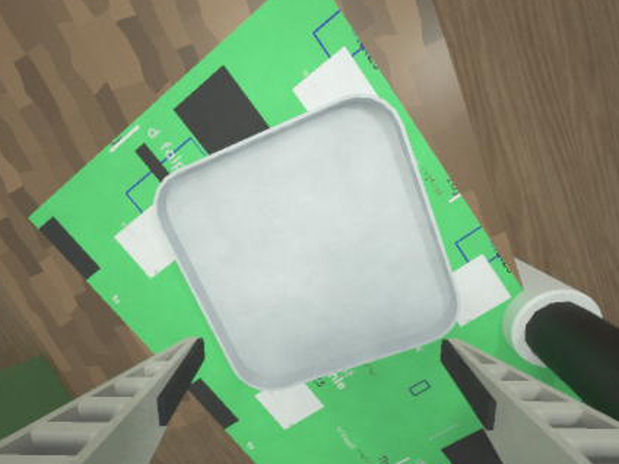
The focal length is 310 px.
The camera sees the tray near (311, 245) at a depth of 326 mm.
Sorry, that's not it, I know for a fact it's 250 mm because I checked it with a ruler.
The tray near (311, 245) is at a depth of 250 mm.
